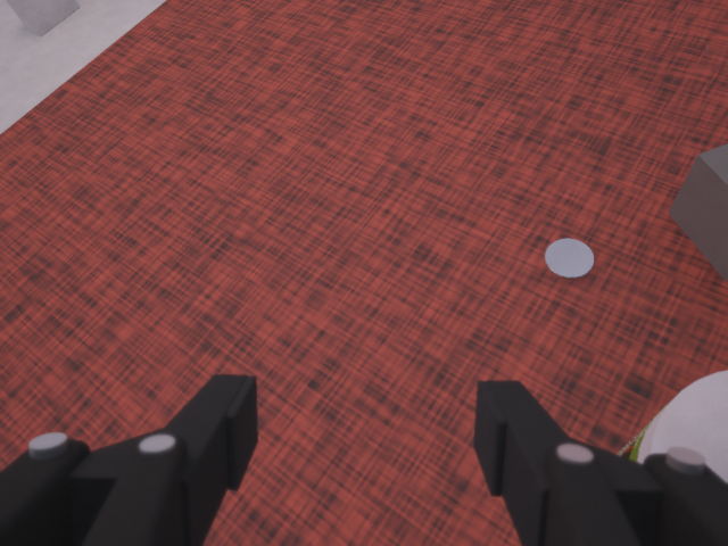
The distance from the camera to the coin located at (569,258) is 27.2 cm.
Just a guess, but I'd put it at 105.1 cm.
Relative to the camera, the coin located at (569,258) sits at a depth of 27.2 cm.
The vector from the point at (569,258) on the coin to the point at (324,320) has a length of 12.7 cm.
